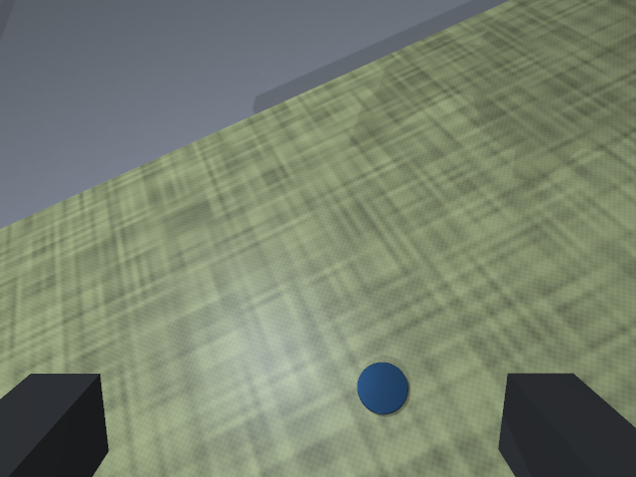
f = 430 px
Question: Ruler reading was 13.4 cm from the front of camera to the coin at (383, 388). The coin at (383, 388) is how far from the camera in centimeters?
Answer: 13.4 cm.

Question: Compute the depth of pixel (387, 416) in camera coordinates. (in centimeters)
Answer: 13 cm.

